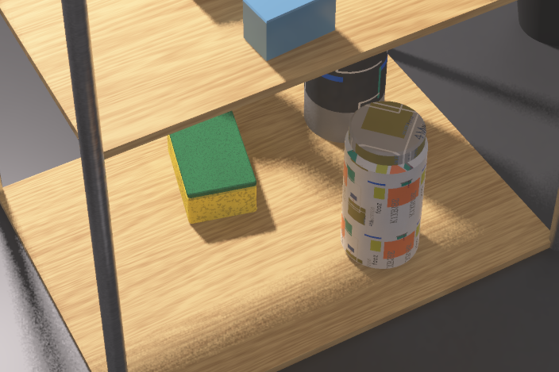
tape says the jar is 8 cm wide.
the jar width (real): 8 cm.
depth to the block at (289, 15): 117.7 cm.
